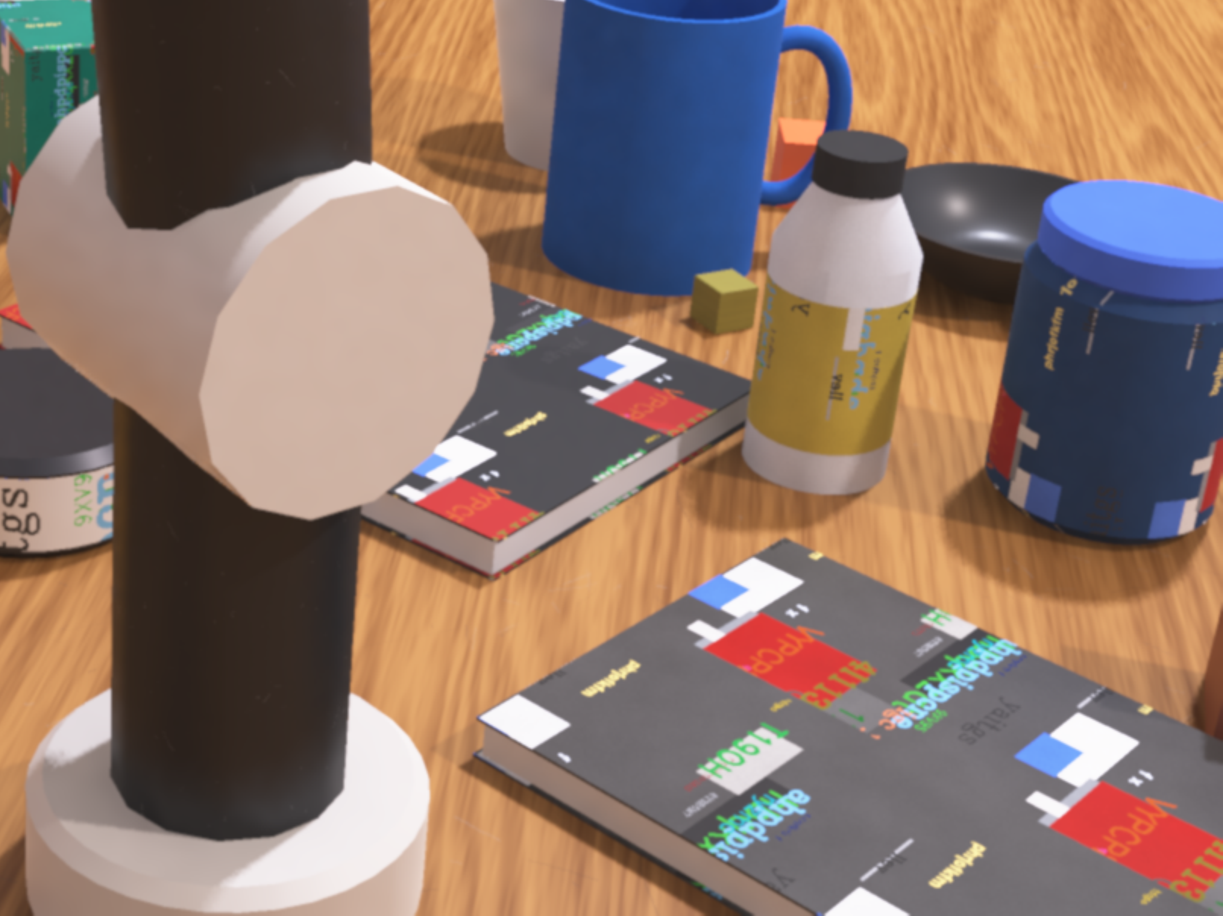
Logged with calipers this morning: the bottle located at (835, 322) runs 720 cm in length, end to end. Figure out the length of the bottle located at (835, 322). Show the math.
720 cm can't be right, so I'll go by the picture.
Depth: about 76.6 cm
Edge pixels: (808, 492), (865, 131)
Apparent span = sqrt((865 - 808)^2 + (492 - 131)^2) = 365 px
Focal length: about 2290 px
Physical span = depth * apparent span / focal length = 76.6 * 365 / 2290 = 12.2 cm
